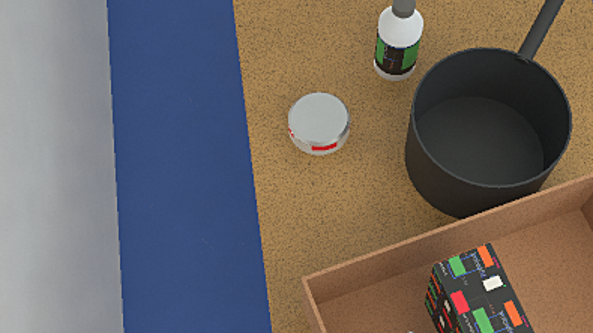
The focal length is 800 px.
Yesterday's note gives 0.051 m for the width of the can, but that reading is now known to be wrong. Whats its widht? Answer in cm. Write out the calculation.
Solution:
Distance ~ 108.0 cm
Endpoints: (288, 123), (349, 123)
Size in pixels = 349 - 288 = 61 px
True size = distance * size in pixels / focal length = 108.0 * 61 / 800 = 8.2 cm
